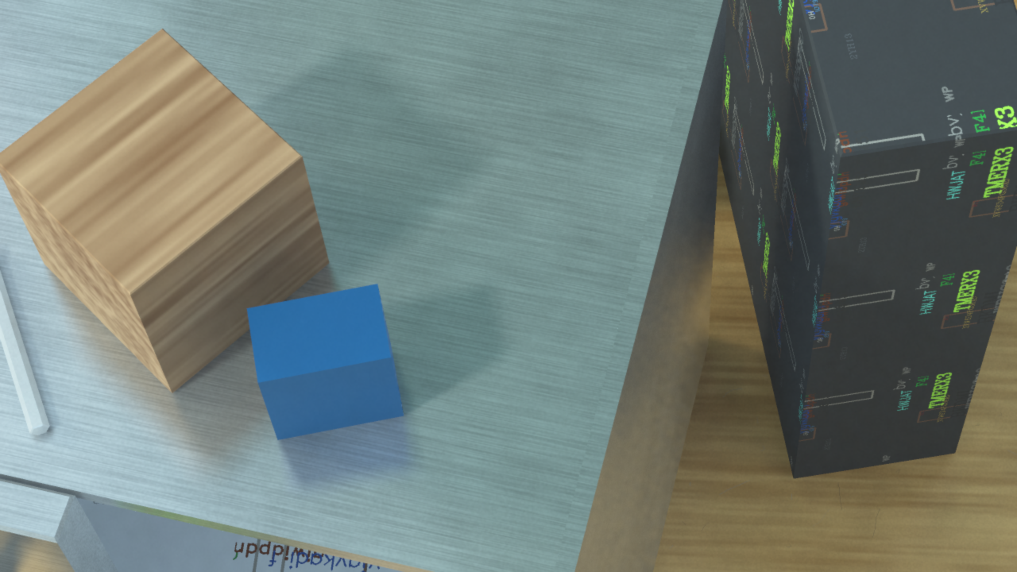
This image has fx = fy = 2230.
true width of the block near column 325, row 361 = 35 mm.
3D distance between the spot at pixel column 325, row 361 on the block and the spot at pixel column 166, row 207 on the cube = 57 mm.
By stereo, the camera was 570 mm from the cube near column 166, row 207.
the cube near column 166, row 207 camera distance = 570 mm.
